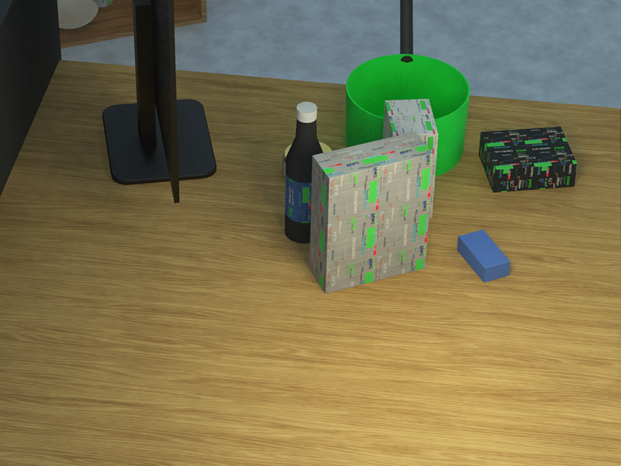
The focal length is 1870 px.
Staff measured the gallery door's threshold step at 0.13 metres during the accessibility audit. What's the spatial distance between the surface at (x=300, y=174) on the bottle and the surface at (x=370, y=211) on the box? ~0.14 metres.
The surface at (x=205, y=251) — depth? ~2.86 metres.
